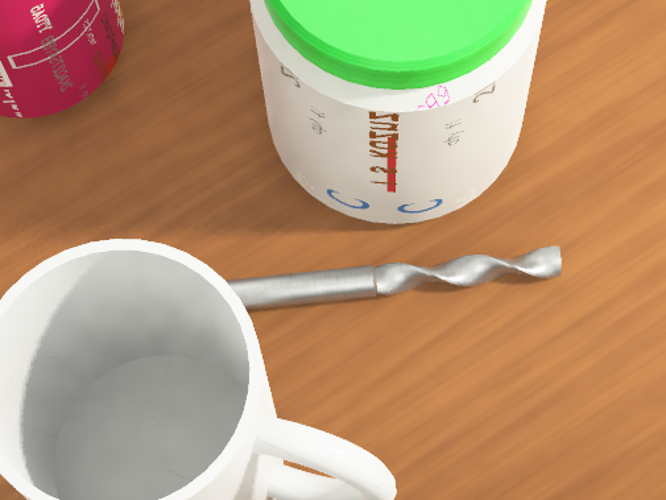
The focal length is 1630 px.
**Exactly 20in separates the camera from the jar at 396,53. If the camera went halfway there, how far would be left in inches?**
10in

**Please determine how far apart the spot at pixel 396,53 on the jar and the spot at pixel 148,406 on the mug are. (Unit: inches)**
6.9in

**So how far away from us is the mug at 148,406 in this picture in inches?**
23.8in

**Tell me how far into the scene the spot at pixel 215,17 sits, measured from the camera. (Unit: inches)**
26.1in

